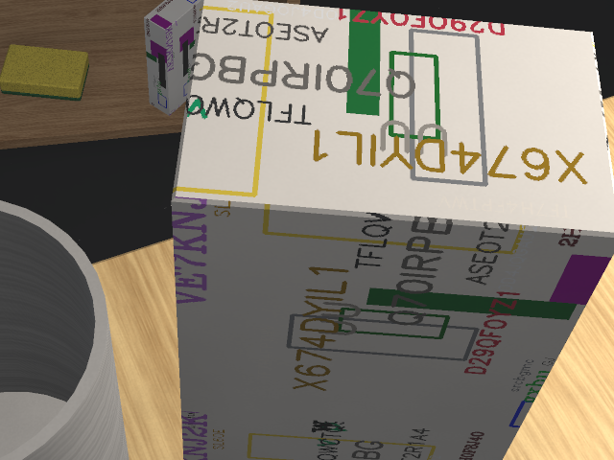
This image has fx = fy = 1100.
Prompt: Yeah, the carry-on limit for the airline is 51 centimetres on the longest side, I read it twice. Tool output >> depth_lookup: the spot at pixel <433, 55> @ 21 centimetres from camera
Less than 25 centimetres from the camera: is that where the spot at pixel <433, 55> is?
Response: Yes.

